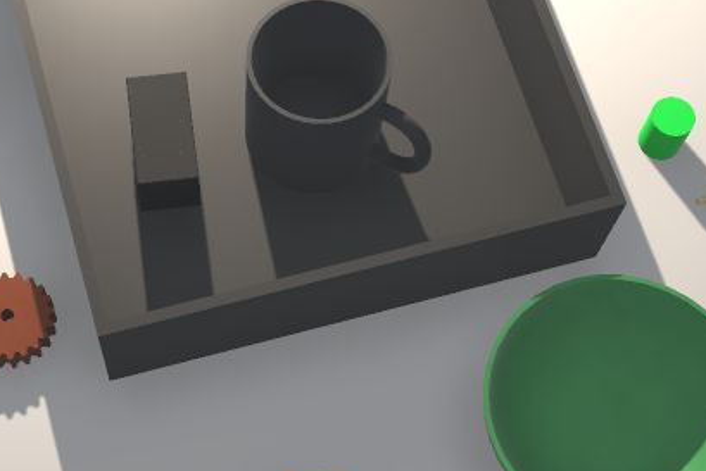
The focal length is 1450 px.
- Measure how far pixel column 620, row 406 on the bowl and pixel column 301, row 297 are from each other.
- 19.8 centimetres
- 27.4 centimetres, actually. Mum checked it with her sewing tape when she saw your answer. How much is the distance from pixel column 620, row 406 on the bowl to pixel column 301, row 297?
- 27.4 centimetres
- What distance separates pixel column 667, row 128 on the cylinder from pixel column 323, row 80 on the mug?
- 29.1 centimetres
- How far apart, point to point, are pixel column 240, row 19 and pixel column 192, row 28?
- 4.3 centimetres
